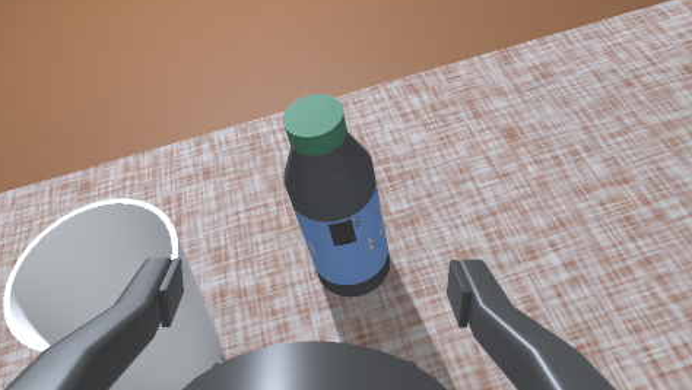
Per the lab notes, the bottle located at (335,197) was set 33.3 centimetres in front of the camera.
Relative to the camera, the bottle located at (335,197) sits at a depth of 33.3 centimetres.
